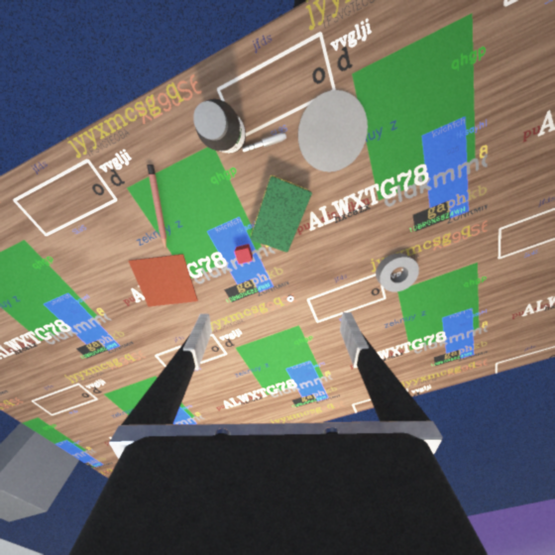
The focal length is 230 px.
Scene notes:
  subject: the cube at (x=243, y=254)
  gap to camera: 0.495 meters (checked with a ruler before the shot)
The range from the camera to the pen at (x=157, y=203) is 0.461 meters.
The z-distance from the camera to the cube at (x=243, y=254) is 0.495 meters.
